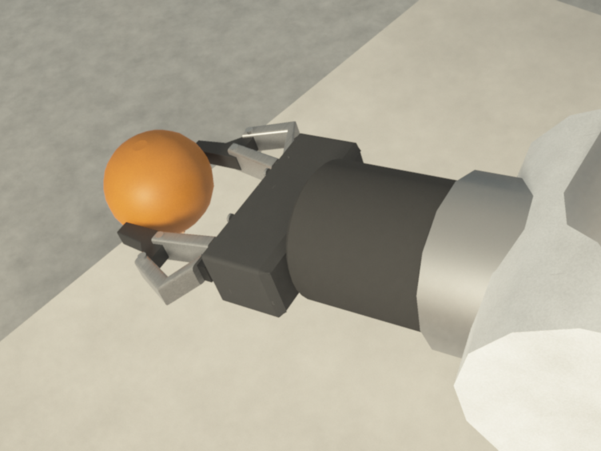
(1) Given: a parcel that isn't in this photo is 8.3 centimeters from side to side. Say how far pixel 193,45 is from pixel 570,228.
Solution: 238.2 centimeters.
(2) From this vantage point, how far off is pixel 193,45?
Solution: 263.1 centimeters.
